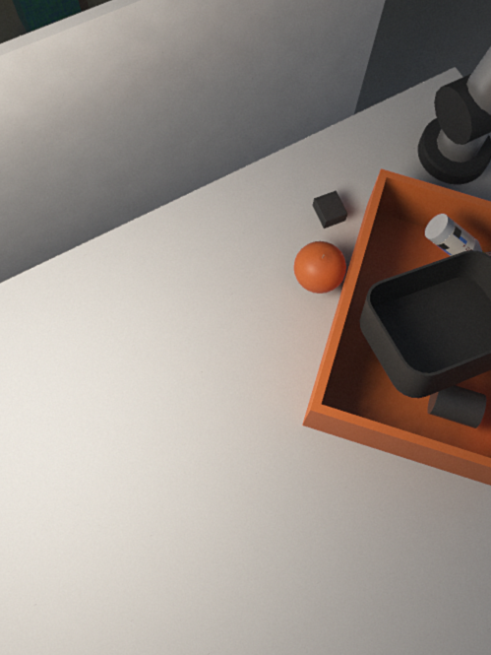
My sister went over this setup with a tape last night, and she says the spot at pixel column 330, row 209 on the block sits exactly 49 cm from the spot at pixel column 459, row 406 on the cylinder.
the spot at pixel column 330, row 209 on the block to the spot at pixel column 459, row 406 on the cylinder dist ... 49 cm
